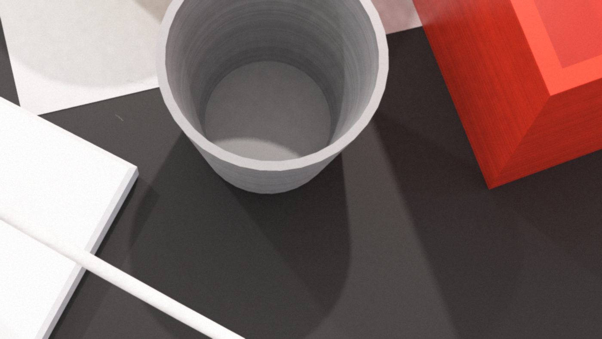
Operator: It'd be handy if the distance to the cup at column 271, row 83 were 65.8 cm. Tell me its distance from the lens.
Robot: 59.8 cm.
